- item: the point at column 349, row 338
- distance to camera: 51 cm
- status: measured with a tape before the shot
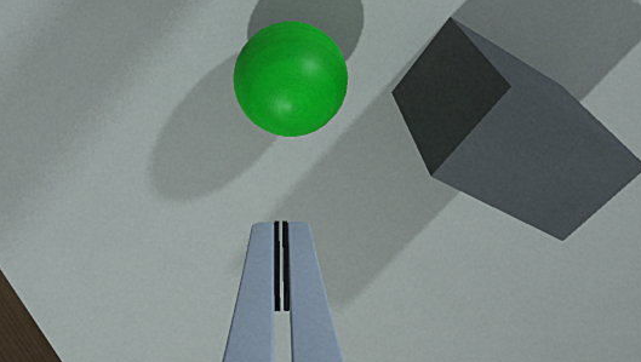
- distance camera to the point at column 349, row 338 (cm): 51
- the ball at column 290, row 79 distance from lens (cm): 27.5
